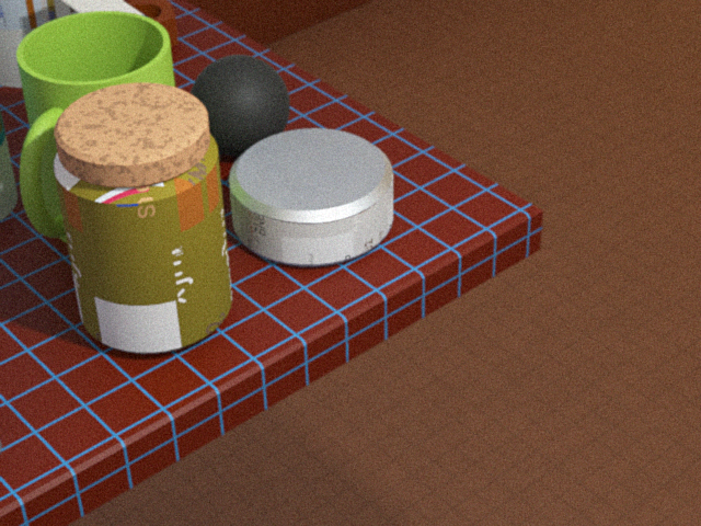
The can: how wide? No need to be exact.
0.08m

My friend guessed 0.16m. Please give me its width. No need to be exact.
0.08m

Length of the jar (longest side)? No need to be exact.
0.13m

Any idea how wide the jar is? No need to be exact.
0.07m

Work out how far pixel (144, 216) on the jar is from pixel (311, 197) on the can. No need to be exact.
0.12m

